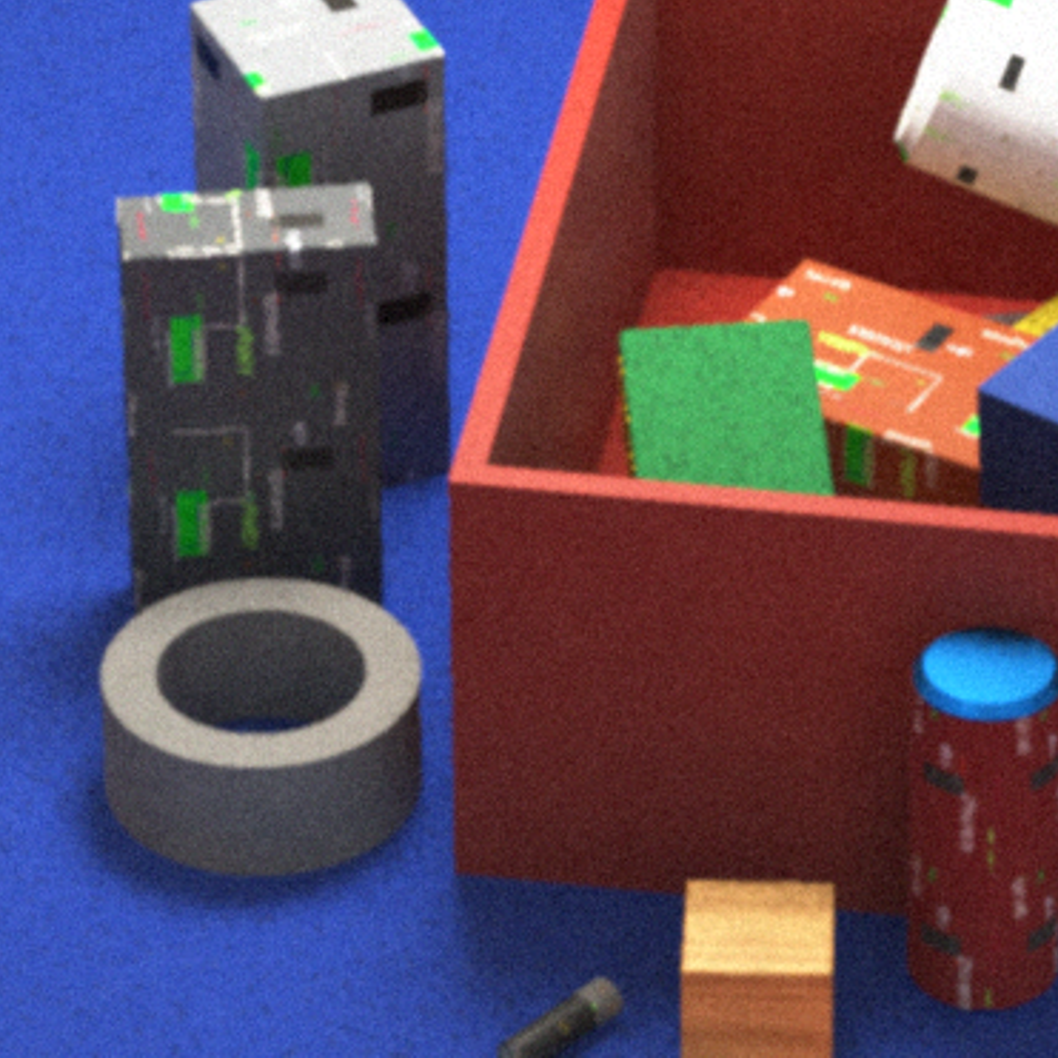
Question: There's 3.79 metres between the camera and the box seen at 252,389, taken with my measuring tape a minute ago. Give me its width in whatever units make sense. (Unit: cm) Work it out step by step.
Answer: Depth ~ 379.0 cm (as stated)
Endpoints: (127, 405), (377, 396)
Span in the image = sqrt((377 - 127)**2 + (405 - 396)**2) = 250 px
Focal length ~ 9550 px
True span = depth * span in the image / focal length = 379.0 * 250 / 9550 = 9.9 cm
